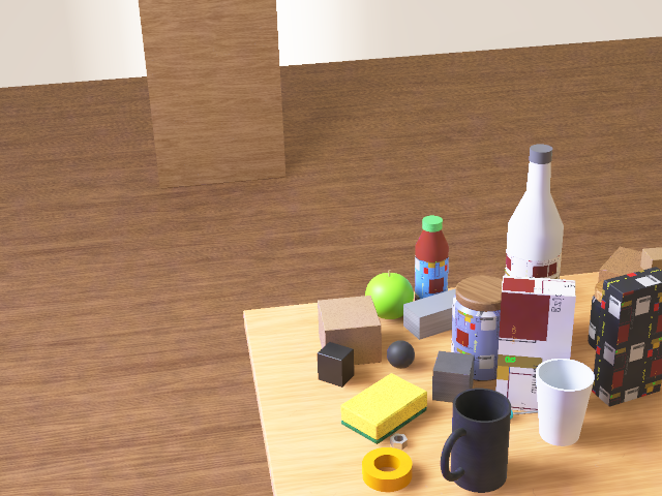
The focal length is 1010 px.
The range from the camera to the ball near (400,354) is 1.41 m.
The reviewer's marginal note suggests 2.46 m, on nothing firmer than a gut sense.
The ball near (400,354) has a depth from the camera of 1.41 m.
